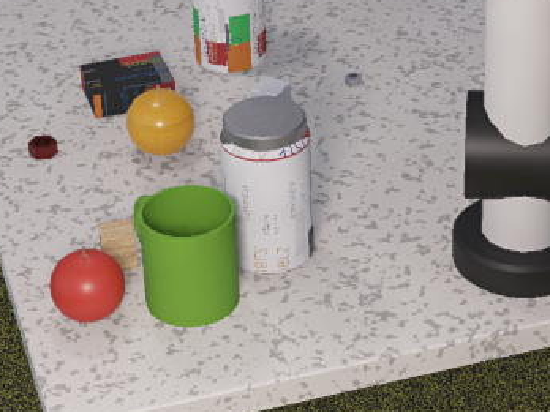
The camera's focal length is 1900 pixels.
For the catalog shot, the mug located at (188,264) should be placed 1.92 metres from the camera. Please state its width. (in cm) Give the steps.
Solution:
Distance ≈ 165.3 cm
Endpoints: (142, 259), (235, 252)
Size in pixels = √((235 - 142)² + (259 - 252)²) = 93 px
True size = distance · size in pixels / focal length = 165.3 · 93 / 1900 = 8.1 cm
